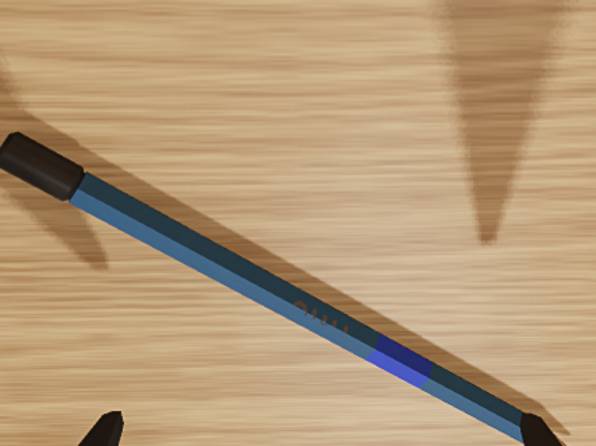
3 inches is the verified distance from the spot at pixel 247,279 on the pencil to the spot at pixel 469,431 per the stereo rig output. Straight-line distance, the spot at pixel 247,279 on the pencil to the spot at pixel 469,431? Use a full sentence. Taking depth into account, the spot at pixel 247,279 on the pencil and the spot at pixel 469,431 are 3 inches apart.
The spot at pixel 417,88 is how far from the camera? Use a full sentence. Along the camera's viewing axis, the spot at pixel 417,88 is 5 inches out.
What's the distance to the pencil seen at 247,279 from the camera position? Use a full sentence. The depth at the pencil seen at 247,279 is 5.6 inches.
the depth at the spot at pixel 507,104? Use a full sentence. In camera coordinates, the spot at pixel 507,104 has a depth of 5.1 inches.
